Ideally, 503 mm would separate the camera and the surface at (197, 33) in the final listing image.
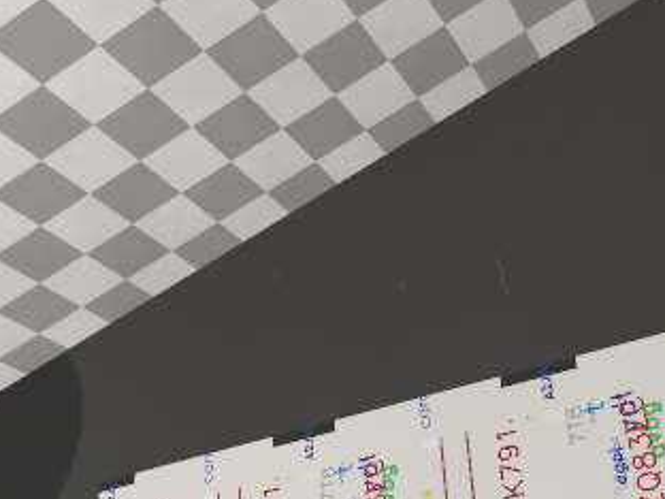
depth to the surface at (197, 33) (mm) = 642
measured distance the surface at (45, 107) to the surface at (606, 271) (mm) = 497
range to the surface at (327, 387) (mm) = 283
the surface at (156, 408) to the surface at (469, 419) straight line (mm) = 113
